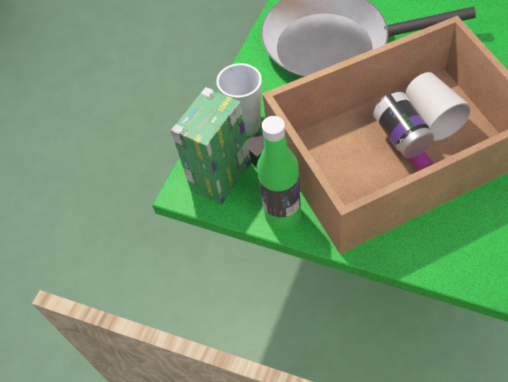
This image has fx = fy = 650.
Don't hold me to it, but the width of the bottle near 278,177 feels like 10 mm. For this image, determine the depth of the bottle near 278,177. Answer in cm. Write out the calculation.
True size ≈ 5.7 cm
Edges: (258, 174), (298, 171)
Size in pixels = √((298 − 258)² + (174 − 171)²) = 40 px
Distance = focal length × true size ÷ size in pixels = 650 × 5.7 ÷ 40 = 92.6 cm
